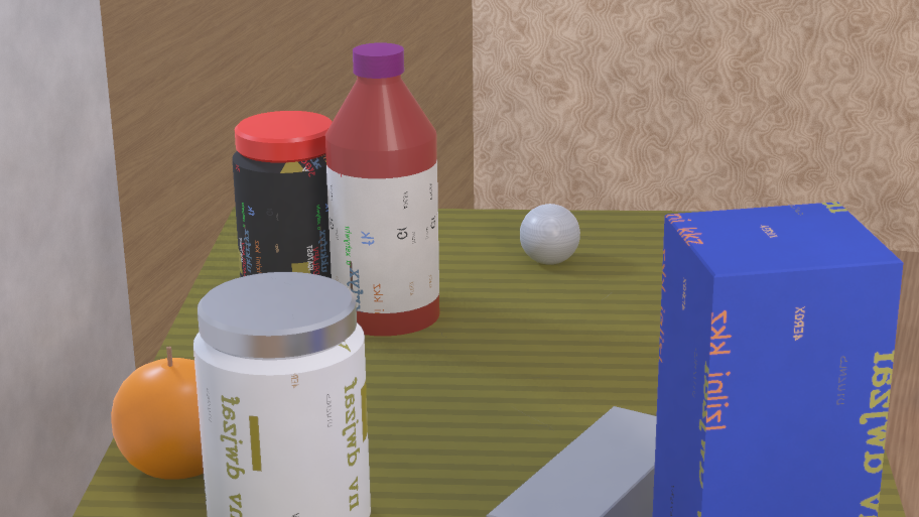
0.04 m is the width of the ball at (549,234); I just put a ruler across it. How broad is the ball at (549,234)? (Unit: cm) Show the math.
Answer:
True span: about 4.0 cm (from the question)
There's nothing to calculate: the width is 4.0 cm.
